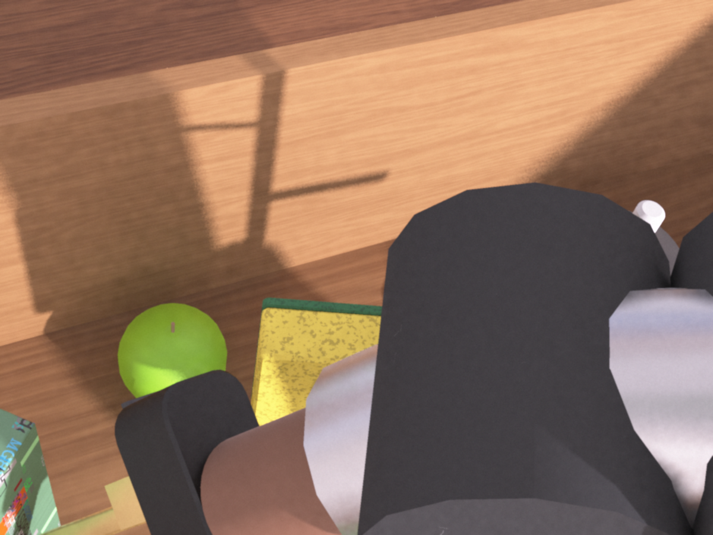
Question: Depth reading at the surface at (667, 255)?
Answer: 82.8 cm

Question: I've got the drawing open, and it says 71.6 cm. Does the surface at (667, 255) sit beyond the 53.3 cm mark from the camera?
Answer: yes

